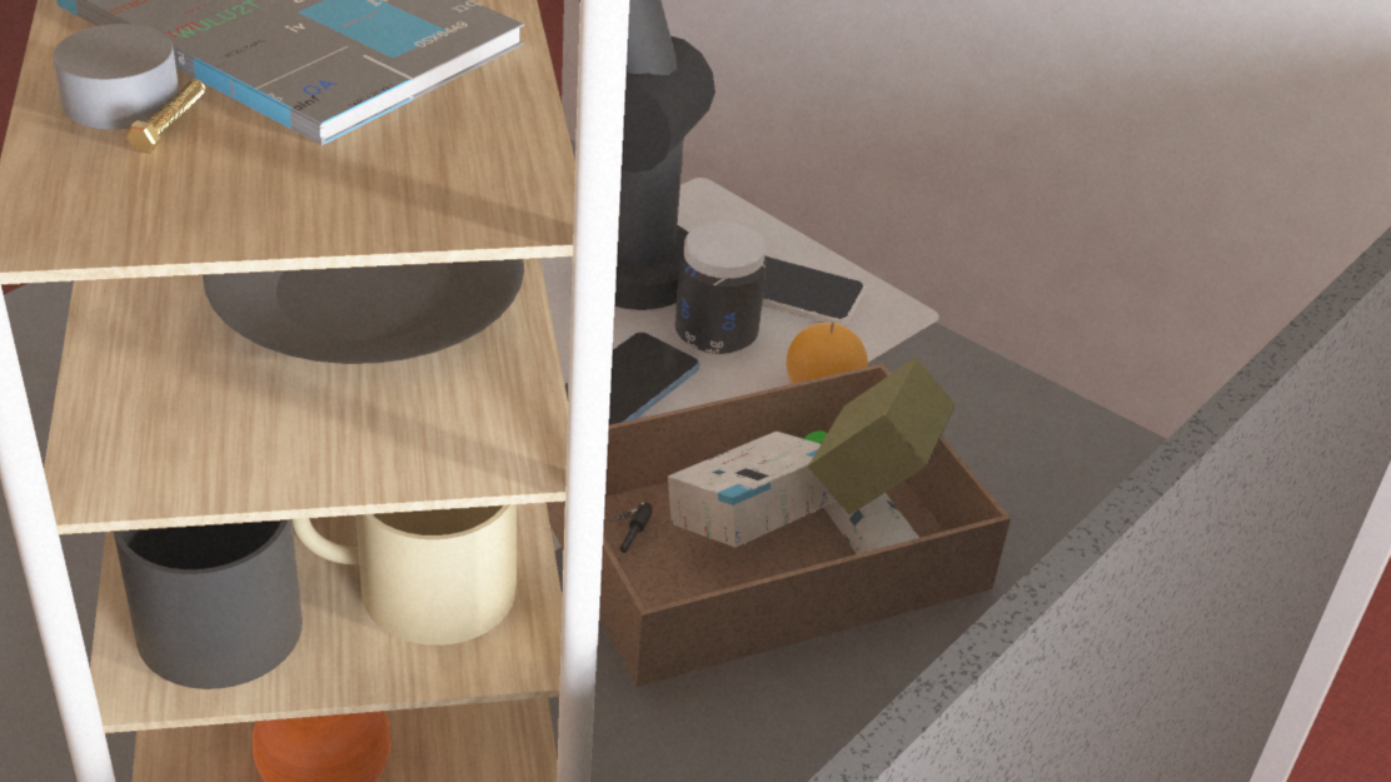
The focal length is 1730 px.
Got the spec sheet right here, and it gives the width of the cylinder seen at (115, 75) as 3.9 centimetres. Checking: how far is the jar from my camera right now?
115.5 centimetres.
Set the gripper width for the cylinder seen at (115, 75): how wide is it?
3.9 centimetres.
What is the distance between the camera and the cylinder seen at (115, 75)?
57.7 centimetres.
